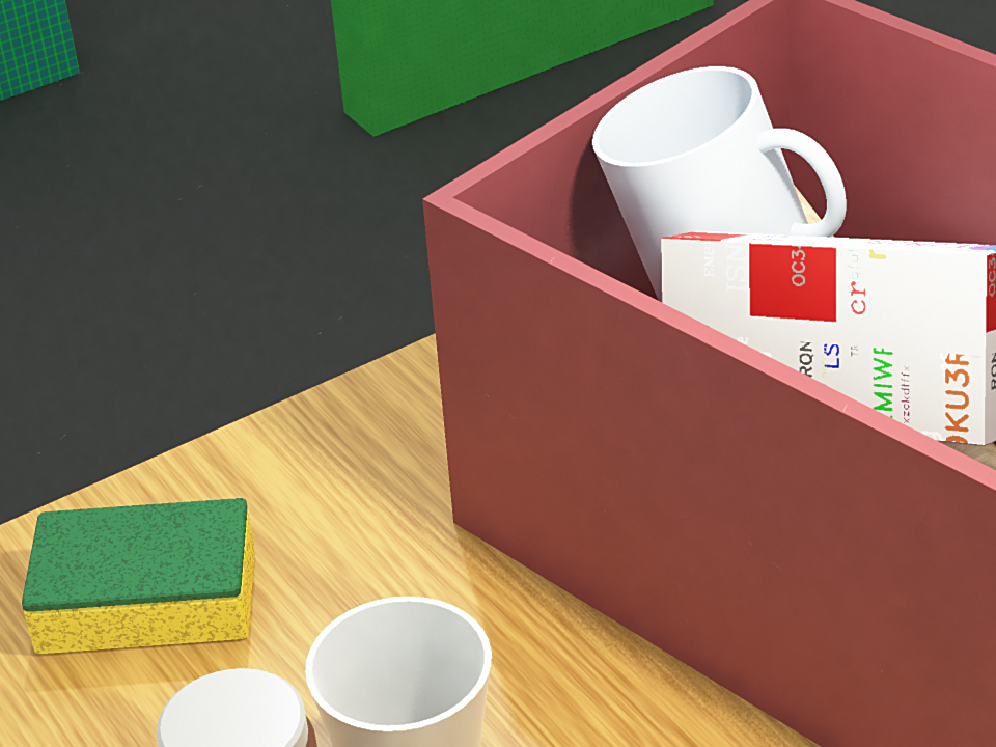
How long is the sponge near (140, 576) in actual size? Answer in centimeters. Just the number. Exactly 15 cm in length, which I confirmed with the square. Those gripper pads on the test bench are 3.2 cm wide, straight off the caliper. 15
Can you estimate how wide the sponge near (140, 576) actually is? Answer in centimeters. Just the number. 10.2
